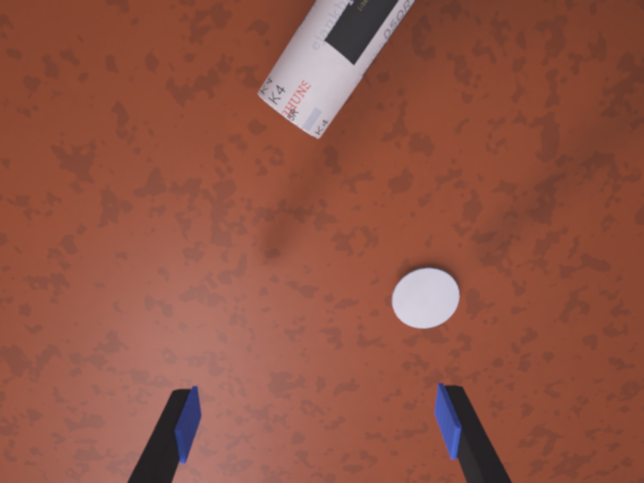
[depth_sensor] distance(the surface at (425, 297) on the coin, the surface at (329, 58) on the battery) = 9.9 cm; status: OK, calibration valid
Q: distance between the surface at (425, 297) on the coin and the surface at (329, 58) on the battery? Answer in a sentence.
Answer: Measured point to point, the surface at (425, 297) on the coin and the surface at (329, 58) on the battery are 9.9 cm apart.
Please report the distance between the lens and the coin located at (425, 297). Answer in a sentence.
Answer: The range from the camera to the coin located at (425, 297) is 16.6 cm.
